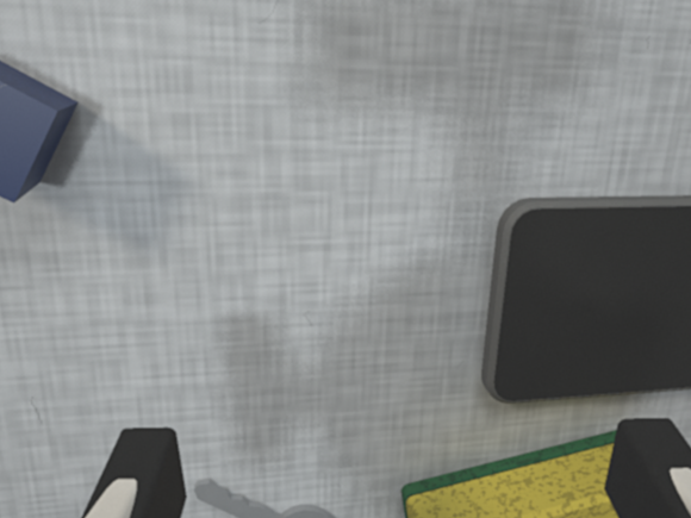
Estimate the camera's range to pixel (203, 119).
About 0.183 metres.

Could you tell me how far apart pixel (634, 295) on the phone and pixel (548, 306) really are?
Around 0.031 metres.

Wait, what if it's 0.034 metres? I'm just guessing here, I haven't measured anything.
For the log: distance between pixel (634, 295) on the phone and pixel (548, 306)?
Looks like 0.031 metres.

